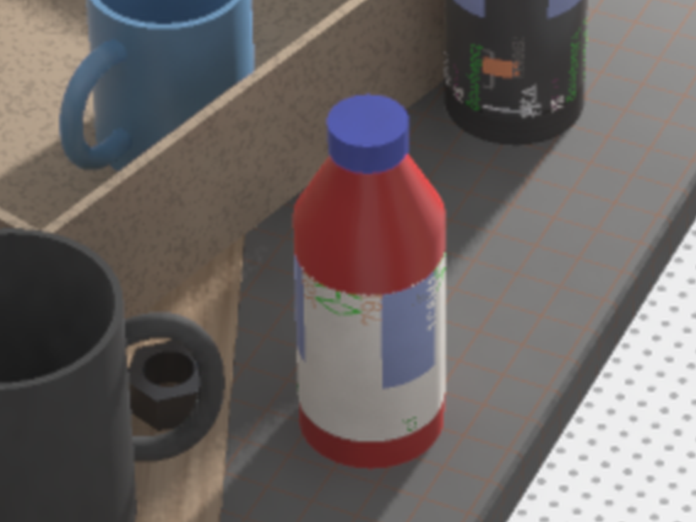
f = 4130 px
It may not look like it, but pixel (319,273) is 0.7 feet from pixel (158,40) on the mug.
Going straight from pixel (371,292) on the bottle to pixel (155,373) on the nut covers 0.5 feet.
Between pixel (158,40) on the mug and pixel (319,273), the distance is 0.7 feet.
